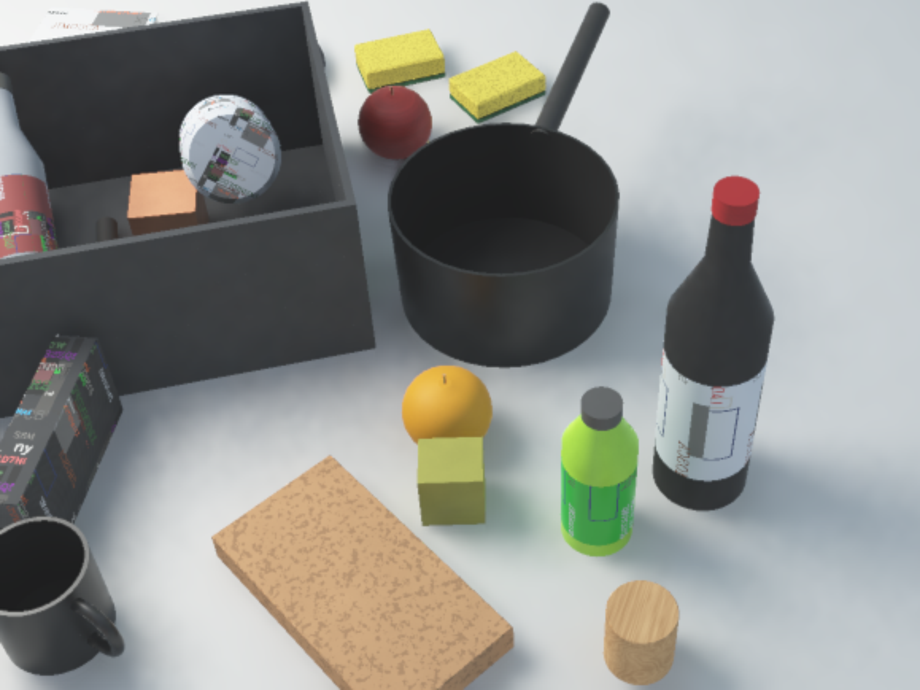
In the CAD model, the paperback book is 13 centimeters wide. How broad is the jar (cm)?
9 centimeters
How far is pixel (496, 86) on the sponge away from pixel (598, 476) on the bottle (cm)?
58 centimeters
